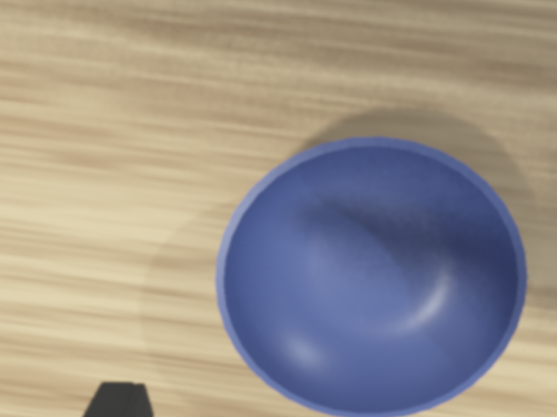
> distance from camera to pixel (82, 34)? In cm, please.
18.3
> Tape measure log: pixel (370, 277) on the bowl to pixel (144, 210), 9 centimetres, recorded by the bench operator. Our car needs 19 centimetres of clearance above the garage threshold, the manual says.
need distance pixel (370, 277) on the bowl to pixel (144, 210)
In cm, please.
9
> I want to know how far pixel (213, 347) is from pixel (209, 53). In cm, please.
11.6
